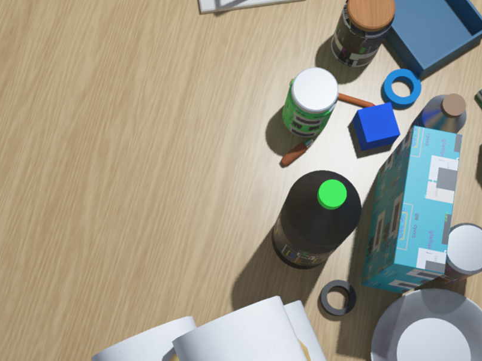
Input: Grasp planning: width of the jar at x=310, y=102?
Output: 0.06 m
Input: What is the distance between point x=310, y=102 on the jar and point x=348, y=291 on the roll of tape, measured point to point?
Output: 0.27 m or so.
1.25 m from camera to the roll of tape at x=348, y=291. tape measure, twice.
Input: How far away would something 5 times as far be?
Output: It works out to 6.25 m.
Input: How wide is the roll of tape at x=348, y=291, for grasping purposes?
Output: 0.05 m wide.
